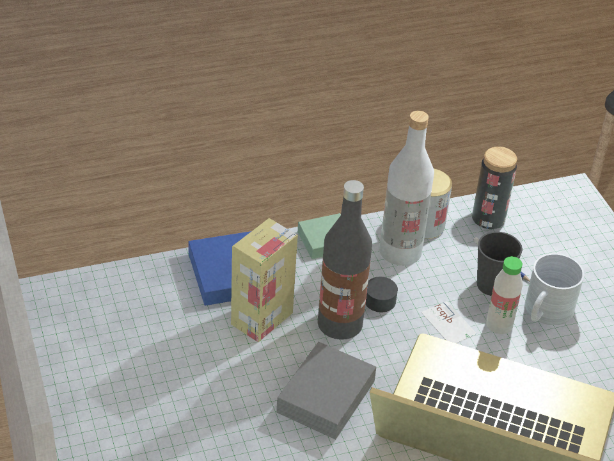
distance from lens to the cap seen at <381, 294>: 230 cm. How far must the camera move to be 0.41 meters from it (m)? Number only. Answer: 1.89
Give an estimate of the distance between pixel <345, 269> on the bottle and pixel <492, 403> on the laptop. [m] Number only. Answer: 0.33
